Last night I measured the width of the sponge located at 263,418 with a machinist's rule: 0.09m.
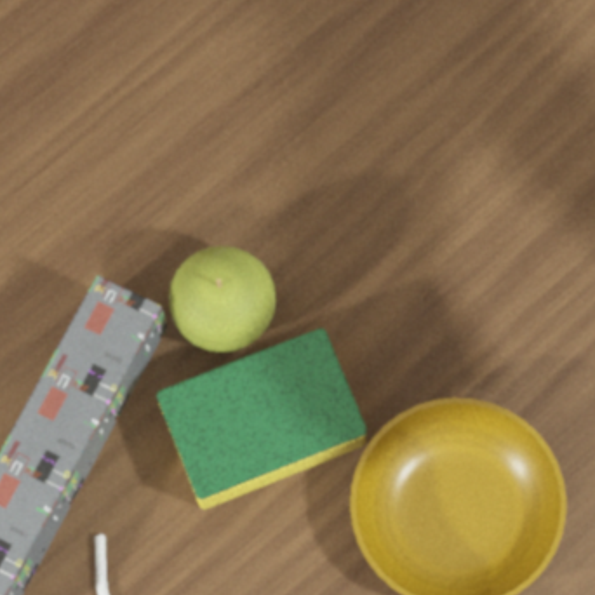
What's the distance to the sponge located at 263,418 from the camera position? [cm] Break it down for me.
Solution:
Actual size = 9.0 cm (as stated)
Edge pixels: (240, 359), (286, 475)
Size in the image = sqrt((286 - 240)^2 + (475 - 359)^2) = 125 px
Focal length: about 2330 px
Distance = focal length * actual size / size in the image = 2330 * 9.0 / 125 = 167.8 cm
